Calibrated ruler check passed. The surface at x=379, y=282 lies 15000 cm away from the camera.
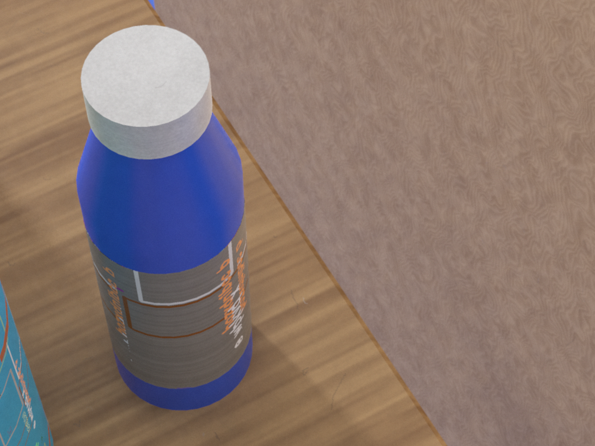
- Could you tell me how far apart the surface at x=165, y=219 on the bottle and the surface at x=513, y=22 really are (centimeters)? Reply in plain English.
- Somewhere around 49 cm.
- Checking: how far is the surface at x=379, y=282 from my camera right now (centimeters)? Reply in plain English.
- That 15000 cm doesn't fit this picture. I'd estimate 123.8 cm.
